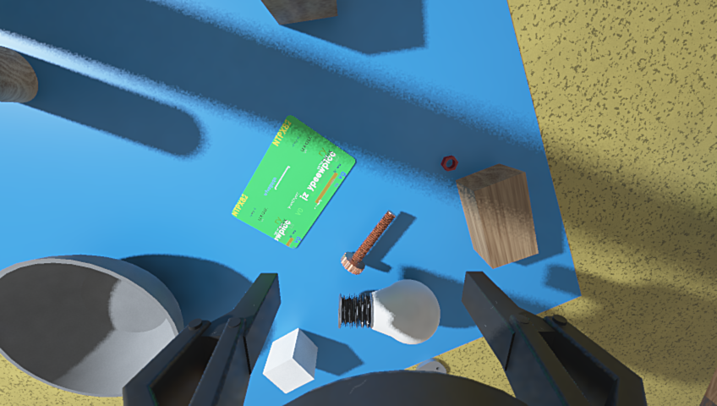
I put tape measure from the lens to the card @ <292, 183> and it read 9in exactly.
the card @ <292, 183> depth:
9in
